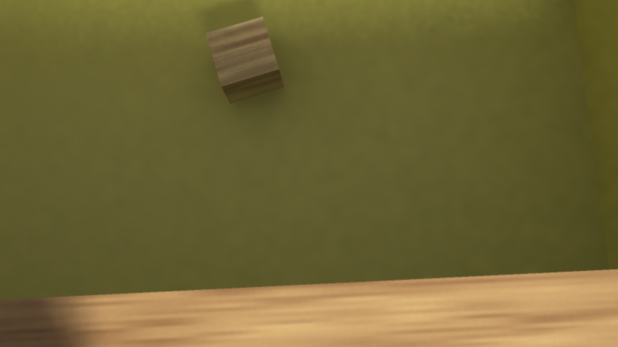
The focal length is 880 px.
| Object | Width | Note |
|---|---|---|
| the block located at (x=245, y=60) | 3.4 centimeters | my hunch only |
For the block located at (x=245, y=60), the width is 1.9 centimeters.
